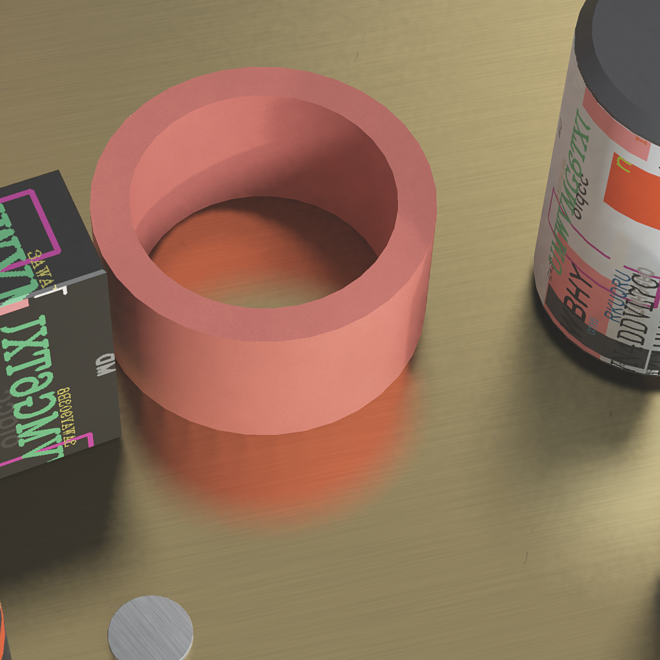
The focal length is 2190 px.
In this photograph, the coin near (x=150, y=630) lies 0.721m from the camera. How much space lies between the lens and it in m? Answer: 0.721m.
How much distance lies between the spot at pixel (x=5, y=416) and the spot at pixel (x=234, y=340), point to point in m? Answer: About 0.08m.
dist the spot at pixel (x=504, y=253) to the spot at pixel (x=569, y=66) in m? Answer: About 0.115m.
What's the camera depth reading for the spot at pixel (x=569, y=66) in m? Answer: About 0.717m.
